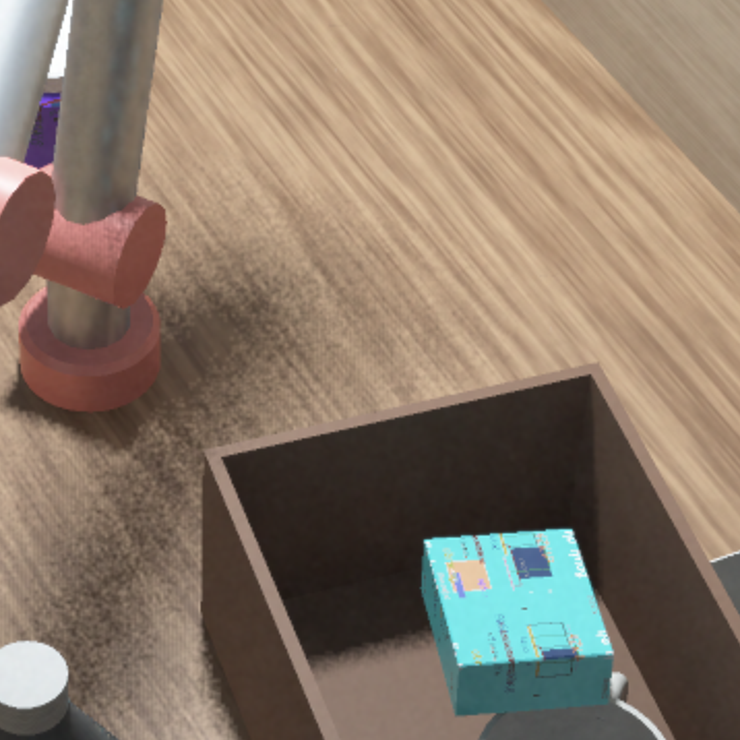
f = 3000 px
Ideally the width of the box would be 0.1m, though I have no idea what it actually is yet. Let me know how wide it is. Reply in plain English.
Width-wise, the box comes in at 0.07m.
